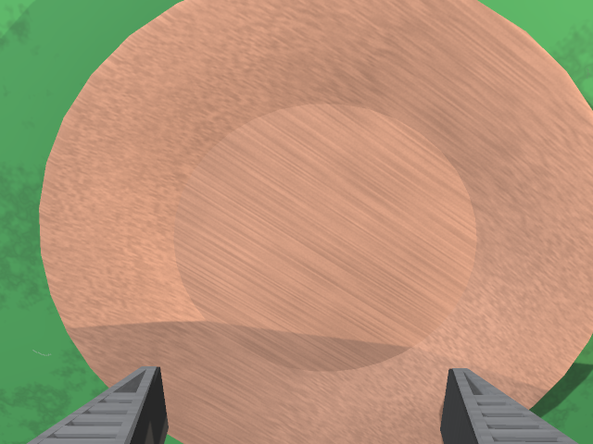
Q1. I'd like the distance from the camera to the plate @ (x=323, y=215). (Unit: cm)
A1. Approximately 22.4 centimeters.

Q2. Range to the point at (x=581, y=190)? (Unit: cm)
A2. Close to 19.9 centimeters.

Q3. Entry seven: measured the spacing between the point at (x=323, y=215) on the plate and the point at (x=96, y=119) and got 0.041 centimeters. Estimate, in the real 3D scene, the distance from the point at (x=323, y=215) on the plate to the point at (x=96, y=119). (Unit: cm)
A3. About 9.1 centimeters, going by the photo. Is 0.041 centimeters a typo?

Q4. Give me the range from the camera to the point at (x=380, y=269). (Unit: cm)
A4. Maybe 23.4 centimeters.

